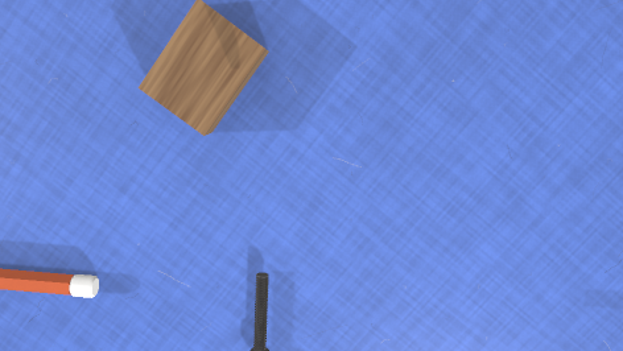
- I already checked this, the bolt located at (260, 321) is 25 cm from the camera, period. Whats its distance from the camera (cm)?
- 25 cm
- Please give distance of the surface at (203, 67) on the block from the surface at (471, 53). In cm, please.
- 11.8 cm
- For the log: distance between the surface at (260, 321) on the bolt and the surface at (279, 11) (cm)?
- 14.5 cm
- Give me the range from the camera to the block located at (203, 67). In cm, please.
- 21.9 cm
